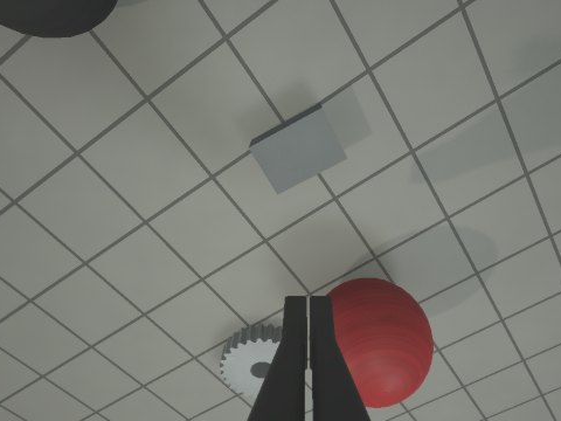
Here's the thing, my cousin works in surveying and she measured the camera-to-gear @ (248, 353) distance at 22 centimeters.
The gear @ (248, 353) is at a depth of 22 centimeters.
